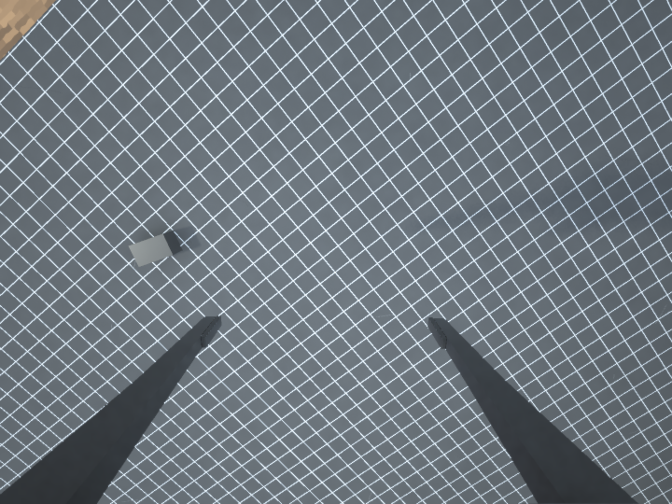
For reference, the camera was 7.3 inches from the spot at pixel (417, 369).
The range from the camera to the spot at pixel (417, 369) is 7.3 inches.
